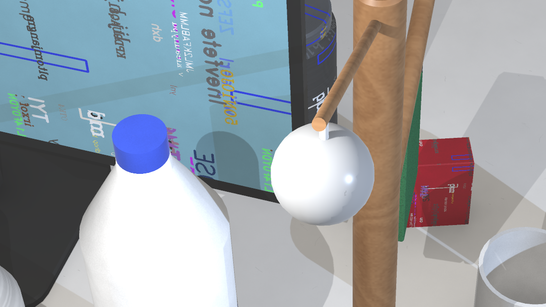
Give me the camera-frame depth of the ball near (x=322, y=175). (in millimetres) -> 496 mm
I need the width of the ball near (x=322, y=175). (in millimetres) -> 39 mm
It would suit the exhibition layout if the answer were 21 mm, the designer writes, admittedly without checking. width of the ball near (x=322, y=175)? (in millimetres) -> 39 mm
